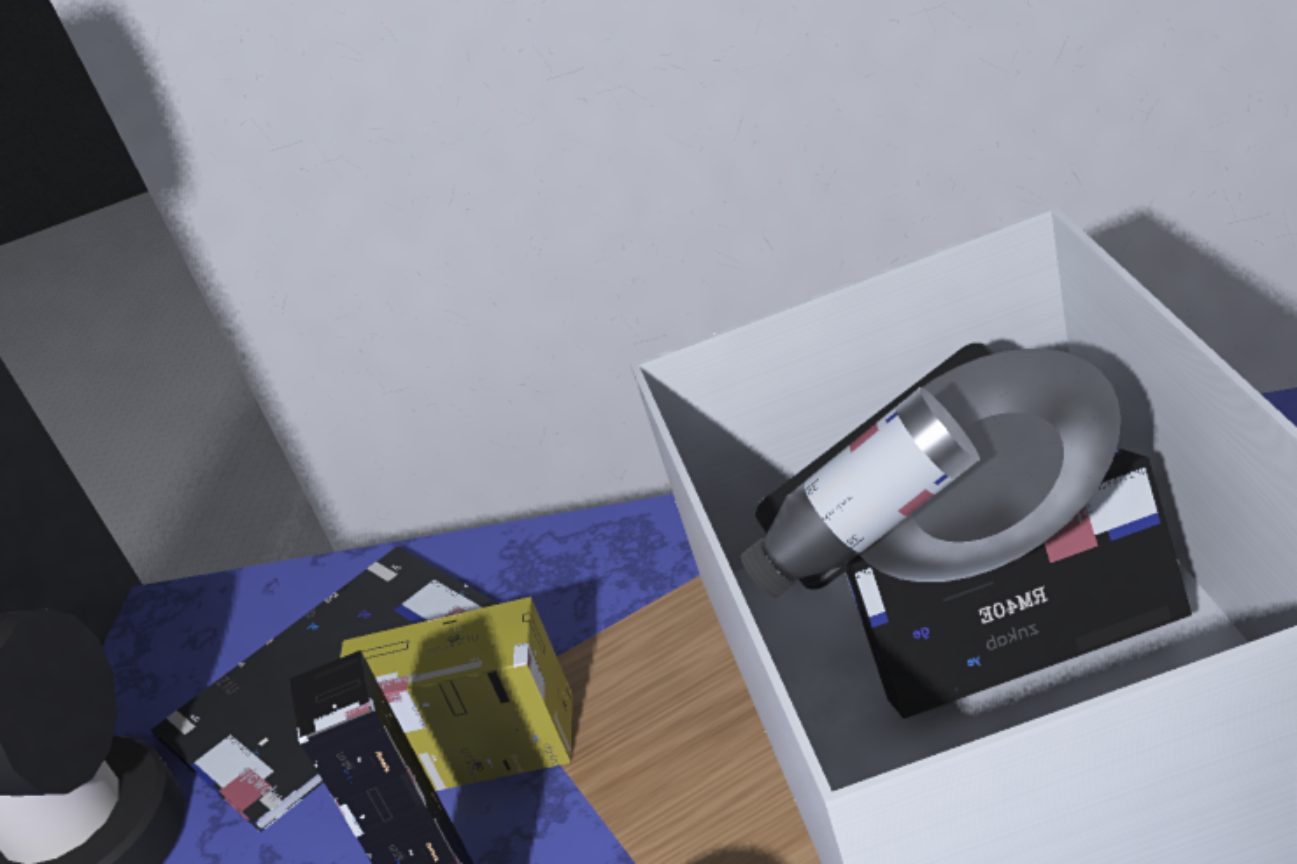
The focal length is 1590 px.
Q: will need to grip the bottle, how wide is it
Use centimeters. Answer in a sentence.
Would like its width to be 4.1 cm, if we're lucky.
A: The true width of the bottle is 4.6 centimetres.
